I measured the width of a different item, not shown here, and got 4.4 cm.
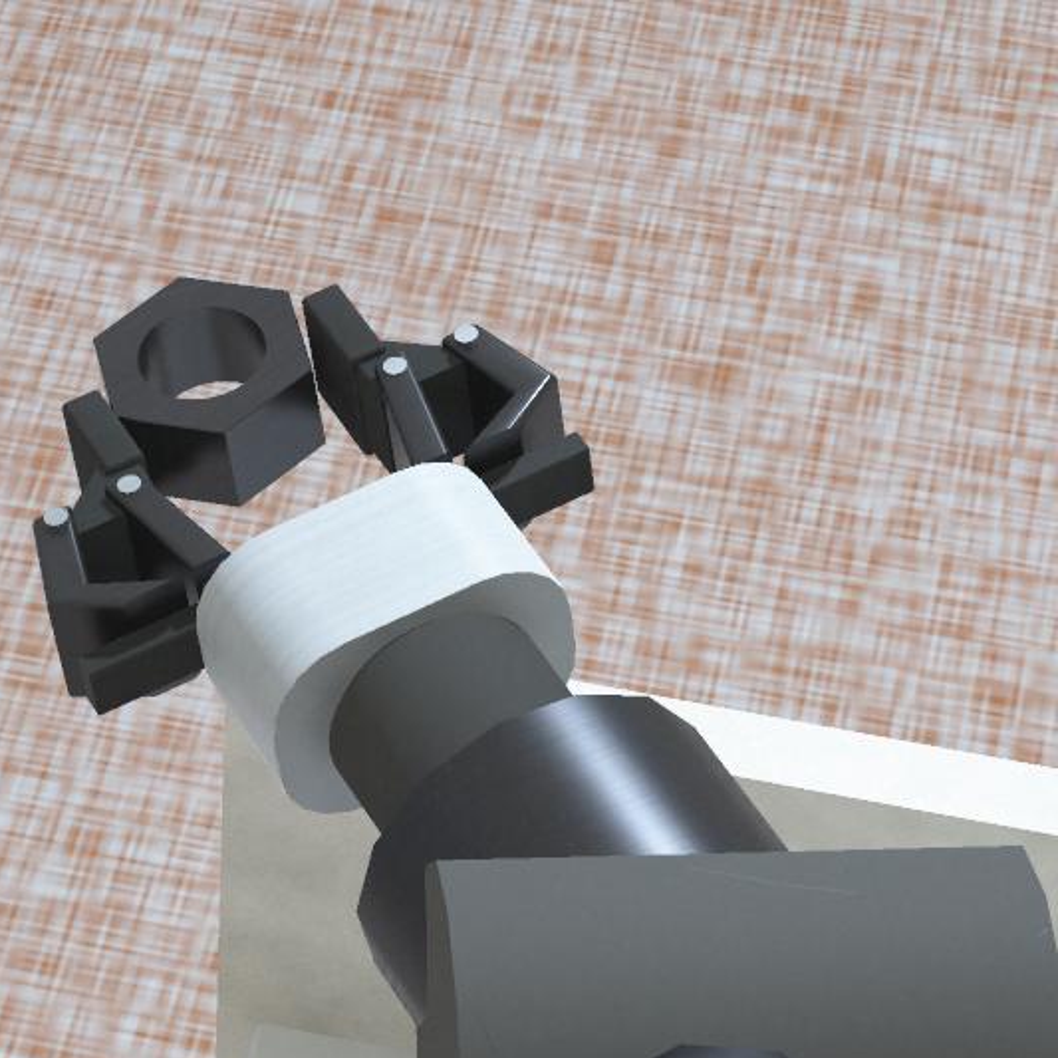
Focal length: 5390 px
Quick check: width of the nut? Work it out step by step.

Distance ≈ 101.4 cm
Opposite edges: (132, 434), (302, 340)
Size in the image = √((302 − 132)² + (434 − 340)²) = 194 px
Actual size = distance × size in the image ÷ focal length = 101.4 × 194 ÷ 5390 = 3.6 cm
